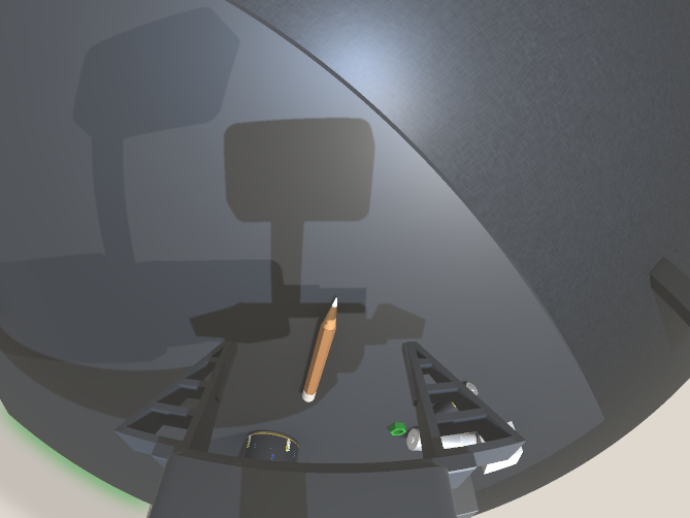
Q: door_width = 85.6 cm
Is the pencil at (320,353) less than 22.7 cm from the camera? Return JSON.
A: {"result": true}
